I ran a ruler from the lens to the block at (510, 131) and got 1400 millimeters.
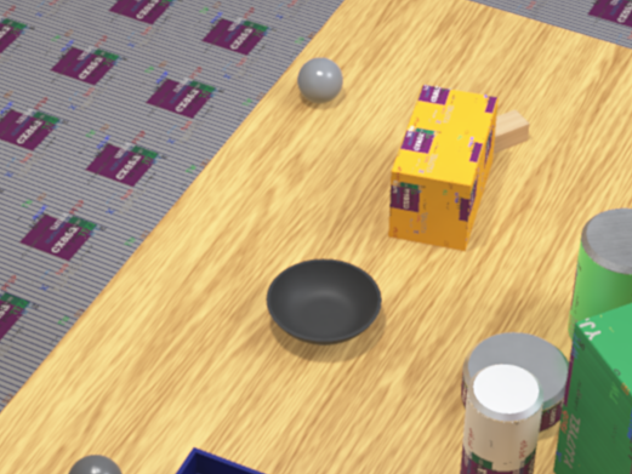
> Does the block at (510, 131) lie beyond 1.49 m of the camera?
no
